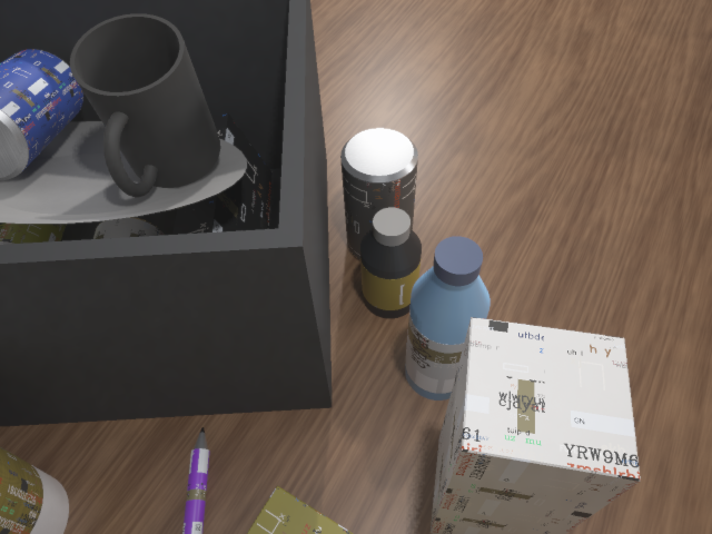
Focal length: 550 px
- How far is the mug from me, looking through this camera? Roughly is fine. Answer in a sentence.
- Relative to the camera, the mug sits at a depth of 37 centimetres.
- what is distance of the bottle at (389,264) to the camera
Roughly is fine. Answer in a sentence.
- The camera sees the bottle at (389,264) at a depth of 45 centimetres.
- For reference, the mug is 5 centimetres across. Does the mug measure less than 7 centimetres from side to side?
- Yes.
